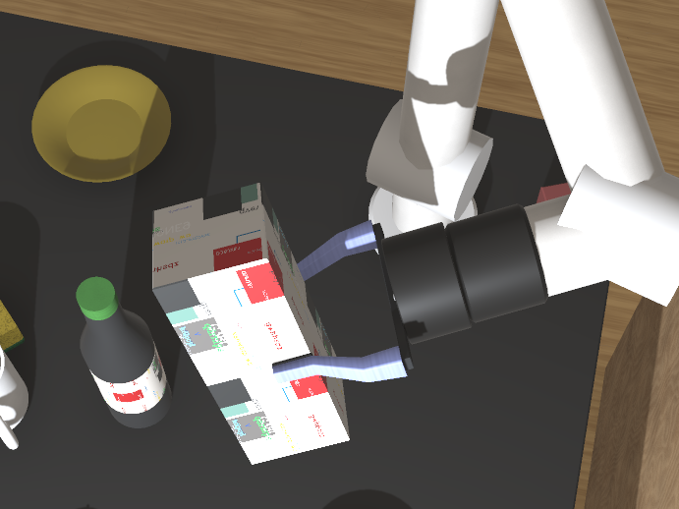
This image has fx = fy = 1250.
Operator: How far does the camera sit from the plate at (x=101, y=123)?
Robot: The depth is 1298 mm.
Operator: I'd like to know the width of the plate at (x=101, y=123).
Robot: The plate at (x=101, y=123): about 139 mm.
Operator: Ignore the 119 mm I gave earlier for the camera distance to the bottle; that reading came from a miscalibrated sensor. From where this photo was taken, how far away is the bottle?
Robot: 1041 mm.
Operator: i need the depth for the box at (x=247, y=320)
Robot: It's about 818 mm away.
